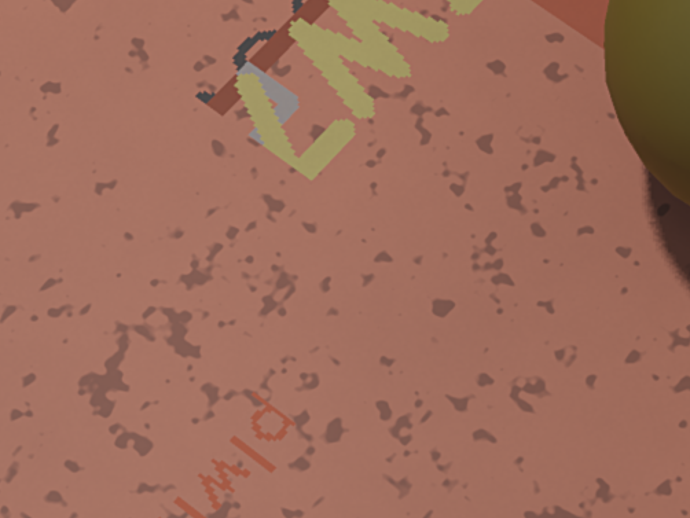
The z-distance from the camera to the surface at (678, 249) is 0.44 m.
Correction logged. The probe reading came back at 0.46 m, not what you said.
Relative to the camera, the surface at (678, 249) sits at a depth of 0.46 m.
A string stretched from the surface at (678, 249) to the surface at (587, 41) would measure 0.04 m.
